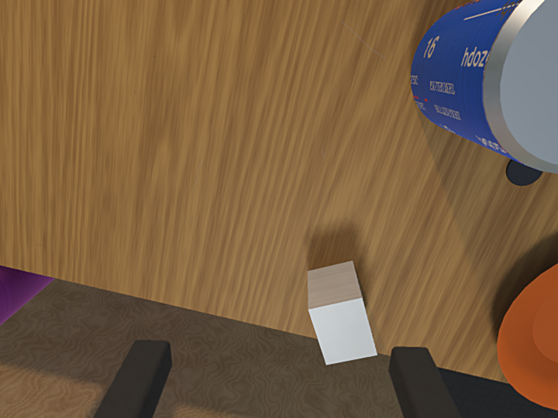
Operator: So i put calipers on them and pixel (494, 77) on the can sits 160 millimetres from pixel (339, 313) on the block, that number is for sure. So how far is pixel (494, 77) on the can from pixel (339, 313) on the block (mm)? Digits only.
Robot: 160
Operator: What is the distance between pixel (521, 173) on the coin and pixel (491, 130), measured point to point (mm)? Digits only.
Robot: 134
